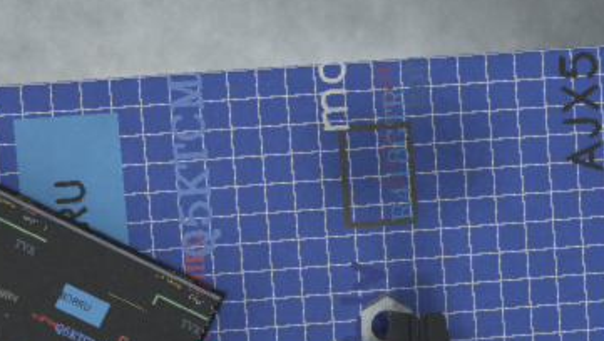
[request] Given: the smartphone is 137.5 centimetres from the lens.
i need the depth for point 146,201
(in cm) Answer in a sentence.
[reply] The depth is 24.3 centimetres.
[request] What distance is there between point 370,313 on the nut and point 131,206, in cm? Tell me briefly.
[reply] Around 10.1 centimetres, point to point.
